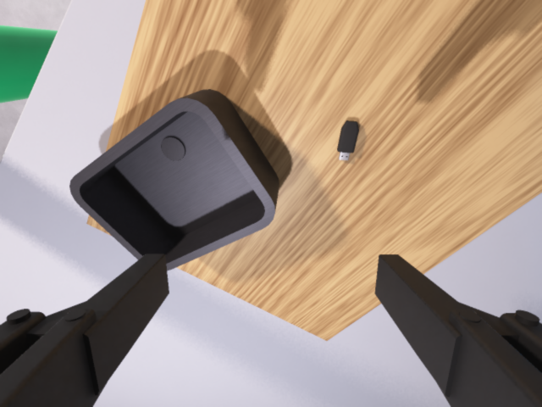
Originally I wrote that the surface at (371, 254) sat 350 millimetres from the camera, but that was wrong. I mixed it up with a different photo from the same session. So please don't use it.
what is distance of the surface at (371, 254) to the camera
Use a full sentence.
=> The z-distance from the camera to the surface at (371, 254) is 258 millimetres.
